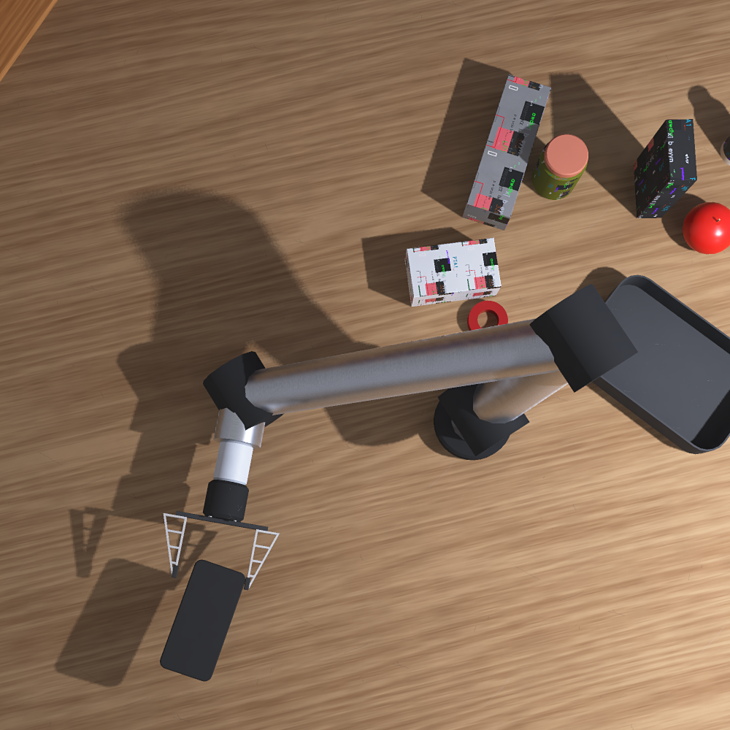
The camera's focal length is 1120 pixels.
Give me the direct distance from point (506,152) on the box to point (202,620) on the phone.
2.6 ft
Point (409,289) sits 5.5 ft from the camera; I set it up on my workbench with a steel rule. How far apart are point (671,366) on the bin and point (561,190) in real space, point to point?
1 ft
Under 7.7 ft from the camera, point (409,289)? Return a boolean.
true
